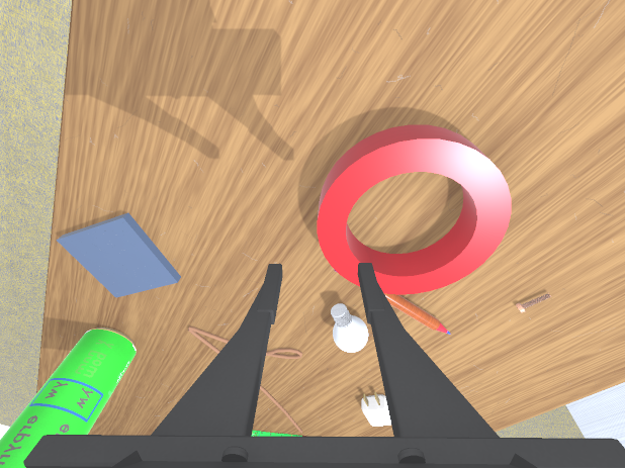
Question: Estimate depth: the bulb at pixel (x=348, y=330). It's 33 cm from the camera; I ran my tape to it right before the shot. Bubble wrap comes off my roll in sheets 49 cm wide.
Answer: That's 33 cm.

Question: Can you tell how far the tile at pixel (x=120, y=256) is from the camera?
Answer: 32 cm from the camera.

